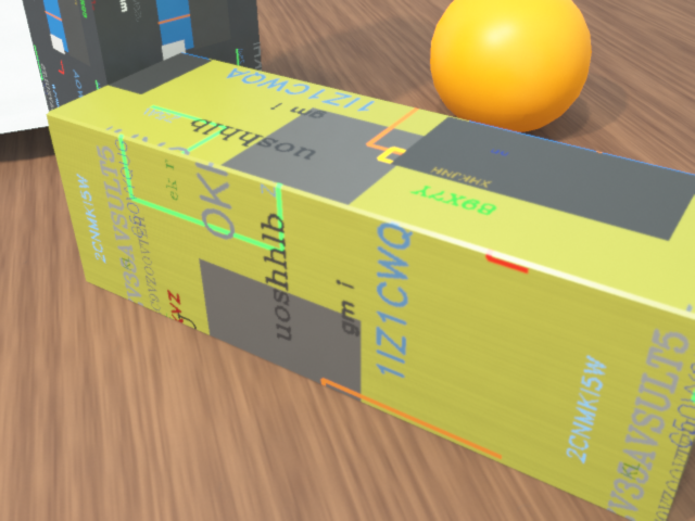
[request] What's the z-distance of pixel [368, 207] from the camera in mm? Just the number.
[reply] 207
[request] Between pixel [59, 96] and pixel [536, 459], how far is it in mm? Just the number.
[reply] 248
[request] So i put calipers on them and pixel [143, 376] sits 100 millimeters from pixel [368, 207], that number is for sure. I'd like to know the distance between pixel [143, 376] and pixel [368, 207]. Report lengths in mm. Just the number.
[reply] 100
